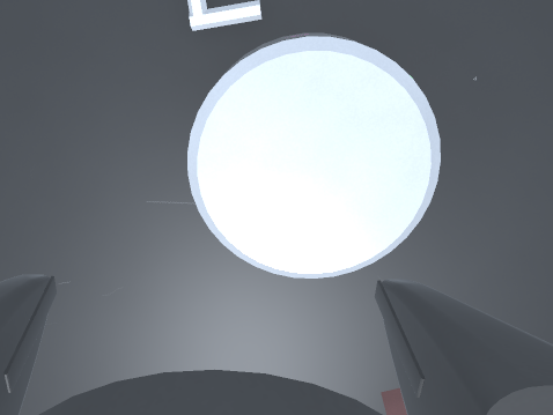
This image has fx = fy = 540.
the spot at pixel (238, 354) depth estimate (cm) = 24.8
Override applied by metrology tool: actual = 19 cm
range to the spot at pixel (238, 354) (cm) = 19
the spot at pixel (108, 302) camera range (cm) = 18.3
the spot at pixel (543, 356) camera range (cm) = 6
